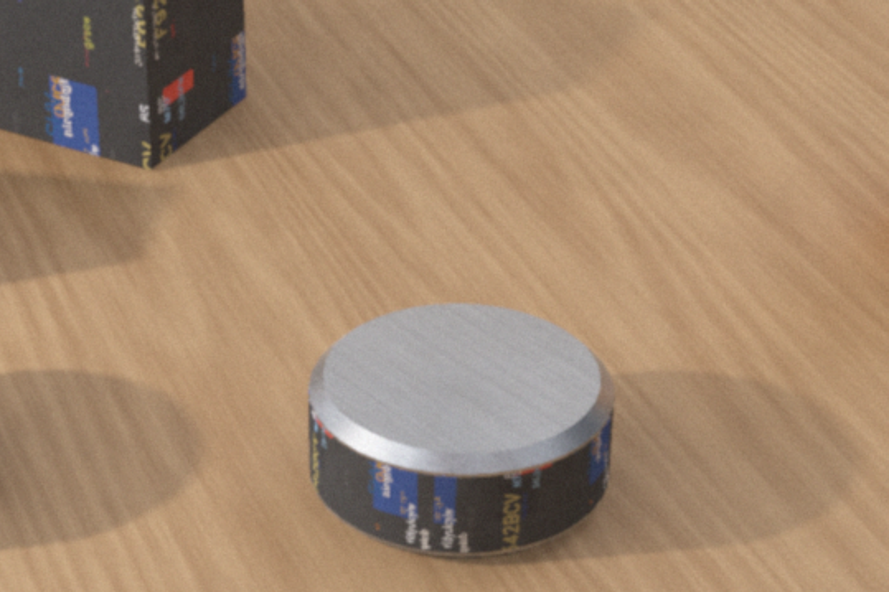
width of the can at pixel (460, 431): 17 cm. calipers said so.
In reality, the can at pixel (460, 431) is 17 cm wide.
